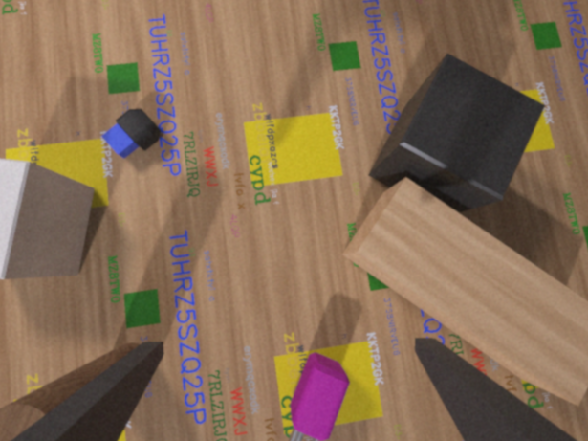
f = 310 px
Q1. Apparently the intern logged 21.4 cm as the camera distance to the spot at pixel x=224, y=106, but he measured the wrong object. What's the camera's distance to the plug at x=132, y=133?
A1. 20.1 cm

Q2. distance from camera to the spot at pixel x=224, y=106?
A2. 22.5 cm

